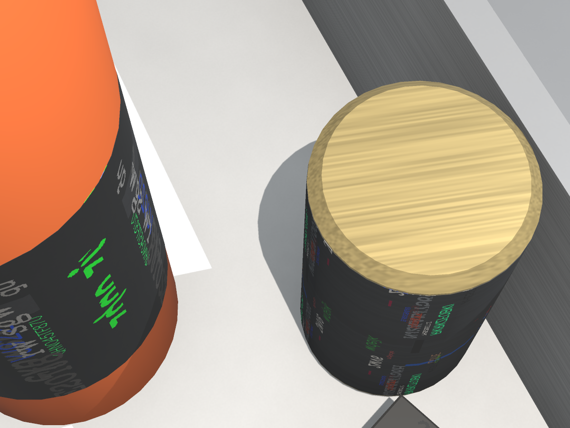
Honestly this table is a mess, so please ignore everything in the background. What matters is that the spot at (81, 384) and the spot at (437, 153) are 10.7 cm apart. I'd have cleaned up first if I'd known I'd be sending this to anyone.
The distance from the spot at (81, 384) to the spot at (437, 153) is 10.7 cm.
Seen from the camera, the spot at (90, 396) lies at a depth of 27.1 cm.
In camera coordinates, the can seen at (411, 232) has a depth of 21.3 cm.
